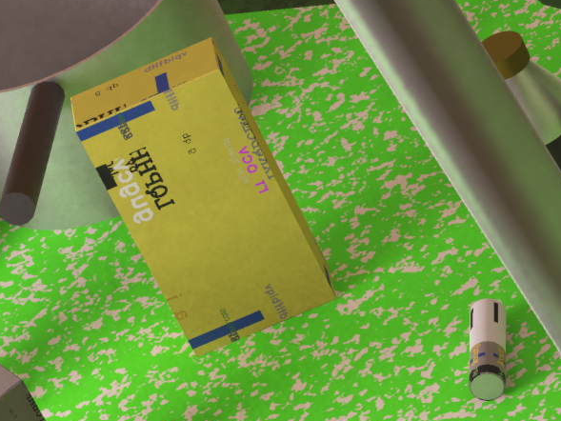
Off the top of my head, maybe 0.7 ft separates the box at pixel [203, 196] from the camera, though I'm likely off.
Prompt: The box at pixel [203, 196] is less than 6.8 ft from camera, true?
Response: No.

